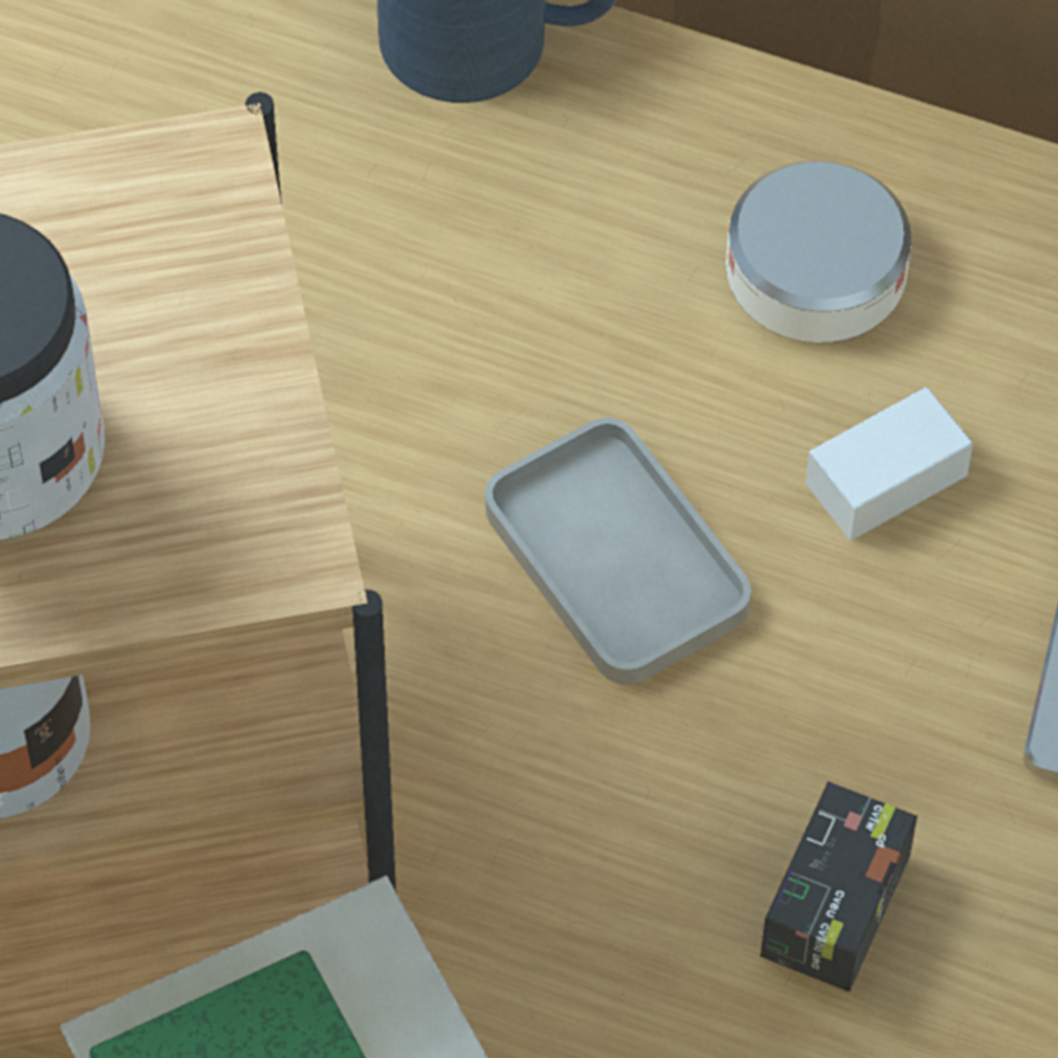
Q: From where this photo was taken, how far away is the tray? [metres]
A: 1.93m, roughly.
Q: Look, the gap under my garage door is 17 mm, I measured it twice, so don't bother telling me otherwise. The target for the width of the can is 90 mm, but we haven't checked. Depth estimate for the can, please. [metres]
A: Approximately 1.97m.
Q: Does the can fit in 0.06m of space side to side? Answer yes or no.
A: no
